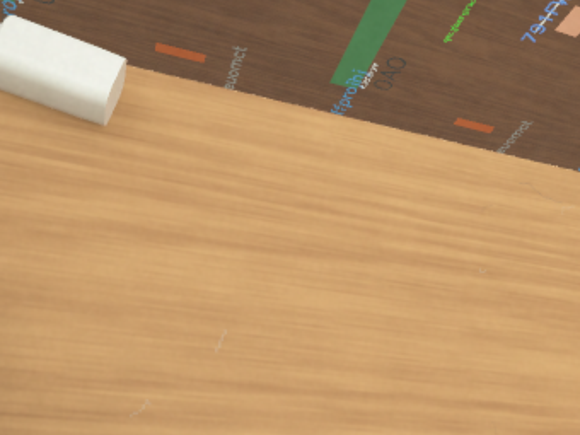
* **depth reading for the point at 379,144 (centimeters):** 17.8
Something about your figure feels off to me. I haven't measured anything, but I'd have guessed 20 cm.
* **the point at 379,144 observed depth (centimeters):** 17.8
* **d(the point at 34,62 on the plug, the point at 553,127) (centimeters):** 67.9
